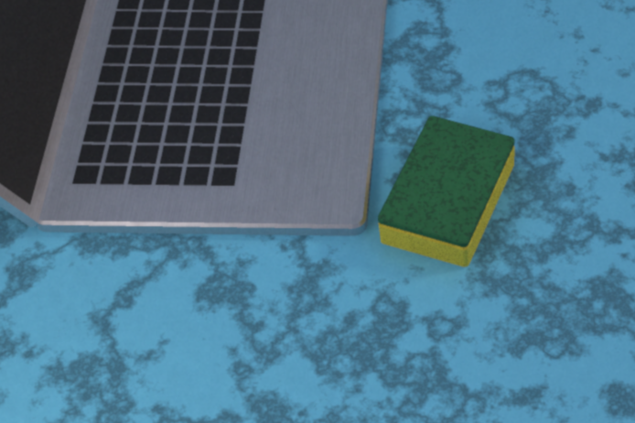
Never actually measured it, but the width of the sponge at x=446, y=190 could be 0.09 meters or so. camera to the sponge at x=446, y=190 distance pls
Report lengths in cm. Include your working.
Actual size ≈ 6.8 cm
Endpoints: (402, 169), (492, 210)
Apparent size = √((492 - 402)² + (210 - 169)²) = 99 px
Focal length ≈ 1370 px
Distance = focal length · actual size / apparent size = 1370 · 6.8 / 99 = 94.1 cm
